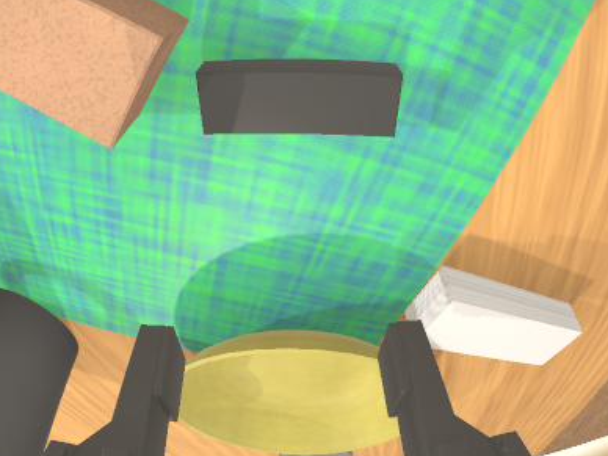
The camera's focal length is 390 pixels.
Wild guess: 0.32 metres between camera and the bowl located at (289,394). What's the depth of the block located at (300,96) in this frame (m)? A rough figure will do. 0.1 metres
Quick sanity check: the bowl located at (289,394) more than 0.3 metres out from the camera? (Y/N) N
